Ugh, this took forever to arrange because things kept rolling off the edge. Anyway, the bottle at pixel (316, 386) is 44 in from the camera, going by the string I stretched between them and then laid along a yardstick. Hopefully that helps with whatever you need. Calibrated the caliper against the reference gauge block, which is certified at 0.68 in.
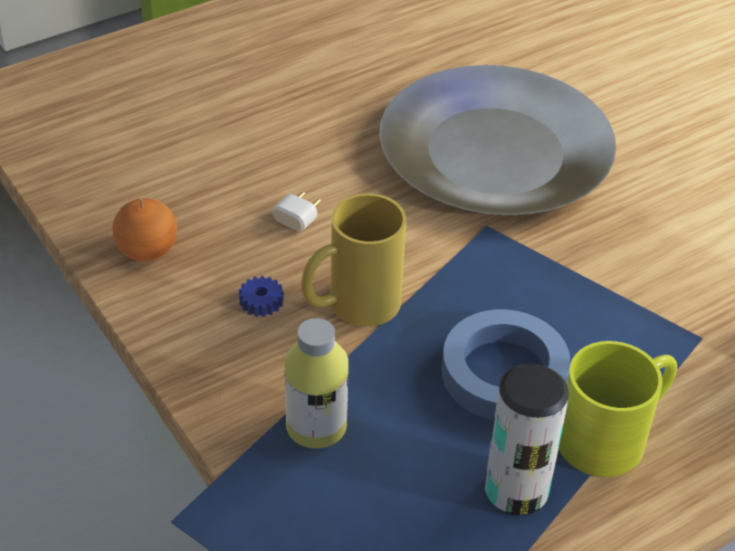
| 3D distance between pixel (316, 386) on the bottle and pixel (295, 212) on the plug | 11.3 in |
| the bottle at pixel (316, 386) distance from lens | 44 in |
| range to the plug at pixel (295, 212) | 53.5 in |
